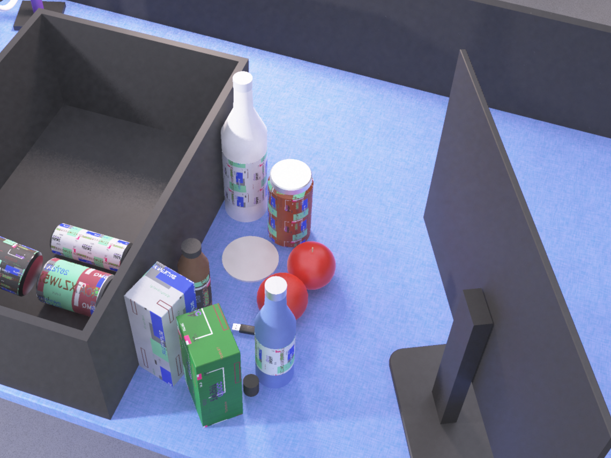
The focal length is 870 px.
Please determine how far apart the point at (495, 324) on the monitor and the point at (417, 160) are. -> around 62.2 cm
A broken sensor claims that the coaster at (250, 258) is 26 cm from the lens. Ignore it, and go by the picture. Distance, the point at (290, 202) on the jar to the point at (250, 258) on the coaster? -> around 13.8 cm
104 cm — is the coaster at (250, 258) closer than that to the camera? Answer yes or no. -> no
